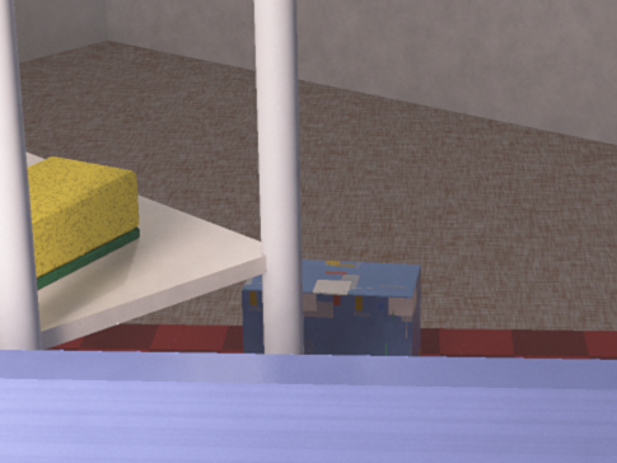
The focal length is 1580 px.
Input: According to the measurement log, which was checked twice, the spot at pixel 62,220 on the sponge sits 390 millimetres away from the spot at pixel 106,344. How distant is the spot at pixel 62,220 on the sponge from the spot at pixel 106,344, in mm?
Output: 390
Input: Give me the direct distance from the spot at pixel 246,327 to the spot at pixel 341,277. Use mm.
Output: 64
